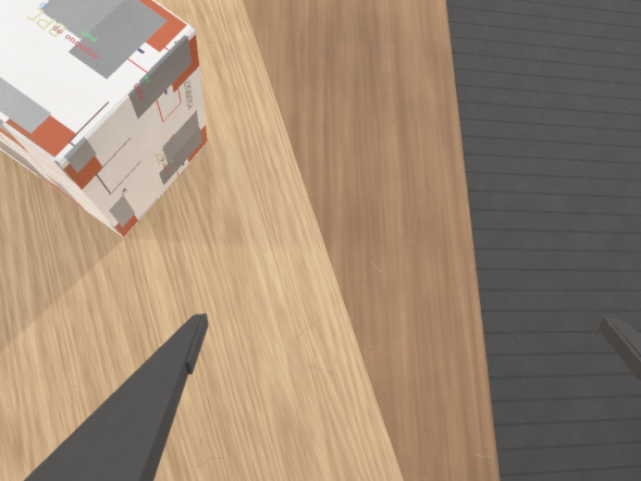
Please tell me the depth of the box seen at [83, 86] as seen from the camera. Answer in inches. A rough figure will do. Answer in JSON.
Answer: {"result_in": 5}
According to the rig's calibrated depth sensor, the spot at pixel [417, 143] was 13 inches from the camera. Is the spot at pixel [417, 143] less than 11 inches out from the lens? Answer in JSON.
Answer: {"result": false}
